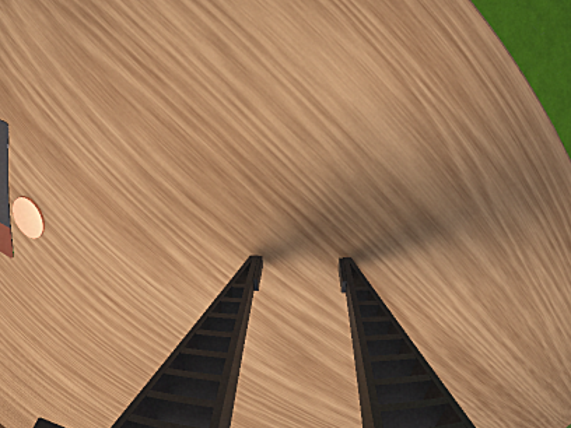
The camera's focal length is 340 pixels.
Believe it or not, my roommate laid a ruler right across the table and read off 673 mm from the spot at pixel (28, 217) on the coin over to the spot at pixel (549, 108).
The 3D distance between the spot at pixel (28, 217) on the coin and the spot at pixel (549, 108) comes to 673 mm.
